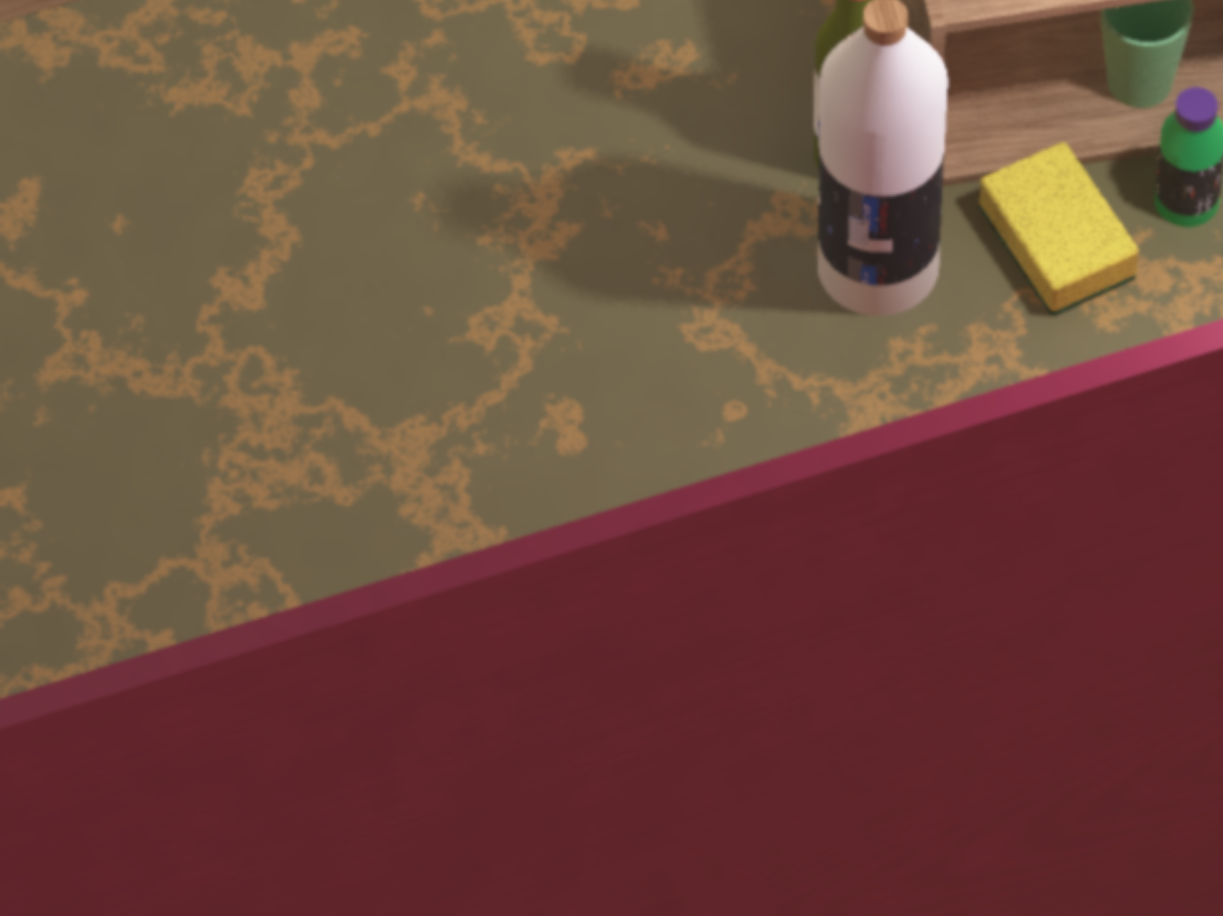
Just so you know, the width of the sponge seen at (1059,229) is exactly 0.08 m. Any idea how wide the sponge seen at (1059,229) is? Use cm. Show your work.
Actual span = 8.0 cm (given)
So the width is 8.0 cm.
